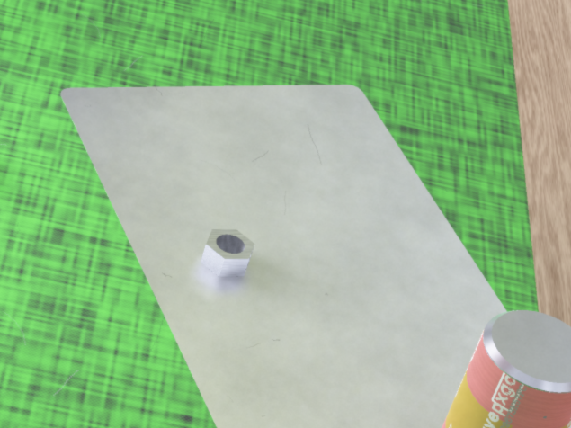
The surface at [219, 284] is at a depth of 50.4 inches.
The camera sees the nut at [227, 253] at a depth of 50.5 inches.
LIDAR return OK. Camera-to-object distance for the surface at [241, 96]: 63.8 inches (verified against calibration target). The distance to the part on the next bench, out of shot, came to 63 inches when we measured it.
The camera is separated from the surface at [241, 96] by 63.8 inches.
